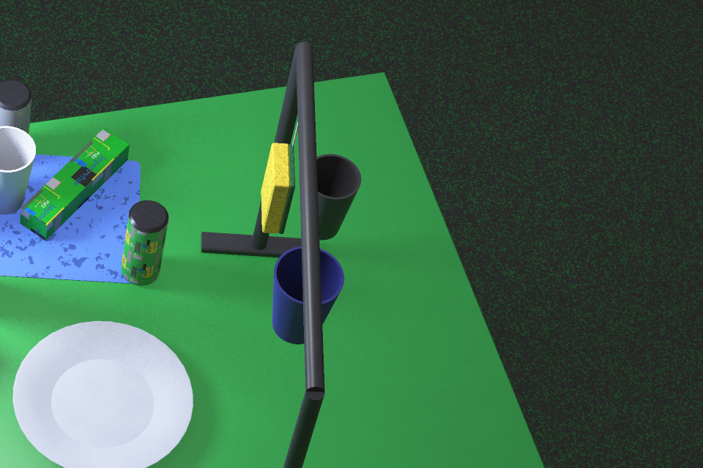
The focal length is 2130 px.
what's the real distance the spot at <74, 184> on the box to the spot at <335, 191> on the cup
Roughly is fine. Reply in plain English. That's roughly 0.5 m.
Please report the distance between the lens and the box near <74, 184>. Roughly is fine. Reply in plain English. About 2.9 m.
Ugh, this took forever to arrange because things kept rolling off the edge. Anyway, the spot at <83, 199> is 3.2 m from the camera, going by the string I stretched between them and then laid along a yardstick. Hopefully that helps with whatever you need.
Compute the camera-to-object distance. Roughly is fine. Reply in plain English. 3.2 m.
